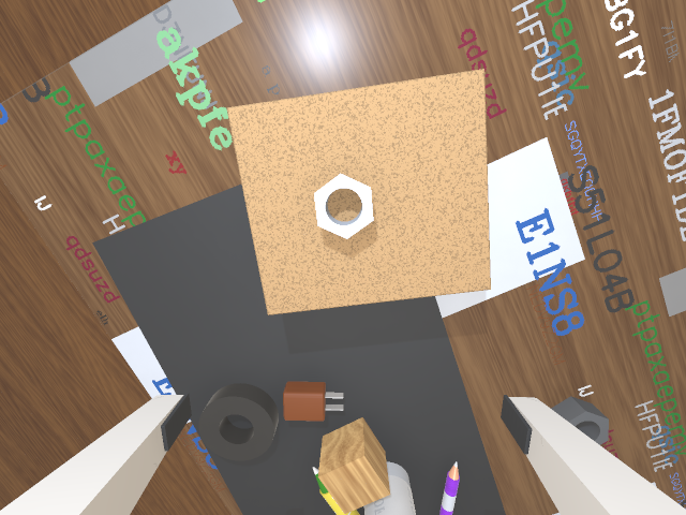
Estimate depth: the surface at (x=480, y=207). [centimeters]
19.8cm.
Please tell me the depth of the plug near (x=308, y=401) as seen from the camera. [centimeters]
28.5cm.
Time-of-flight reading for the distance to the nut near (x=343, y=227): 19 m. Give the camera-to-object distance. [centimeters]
Roughly 18.6cm. The 19 m figure must have the wrong number or unit.
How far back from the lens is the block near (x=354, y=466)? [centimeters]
27cm.
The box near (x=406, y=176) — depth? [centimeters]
19.5cm.
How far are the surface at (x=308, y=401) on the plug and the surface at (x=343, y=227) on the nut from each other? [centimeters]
17.7cm.
